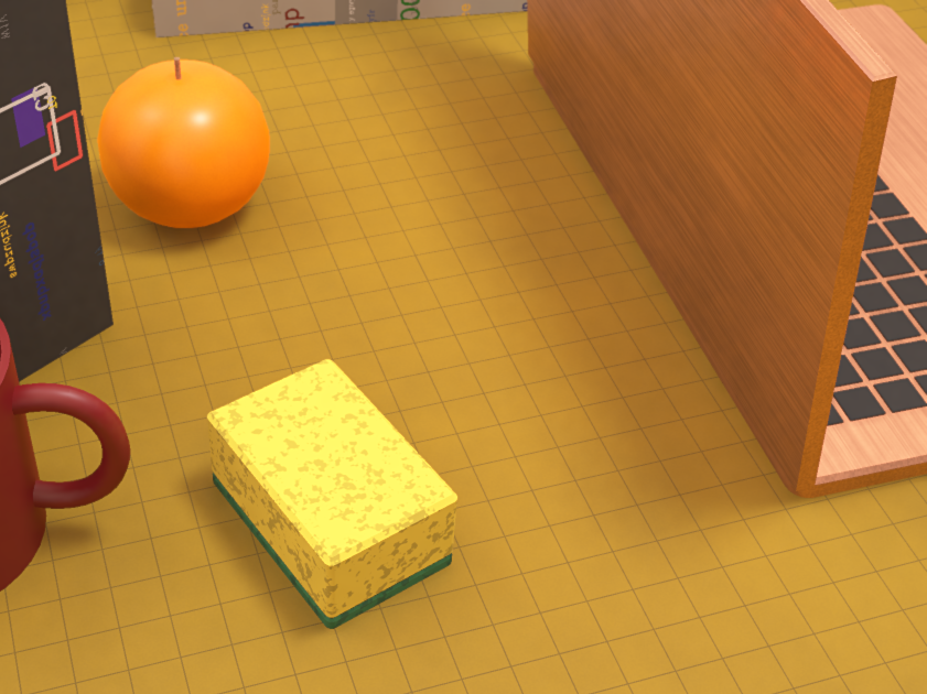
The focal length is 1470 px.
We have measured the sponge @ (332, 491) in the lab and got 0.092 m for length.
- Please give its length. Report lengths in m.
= 0.092
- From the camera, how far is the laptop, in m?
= 0.521
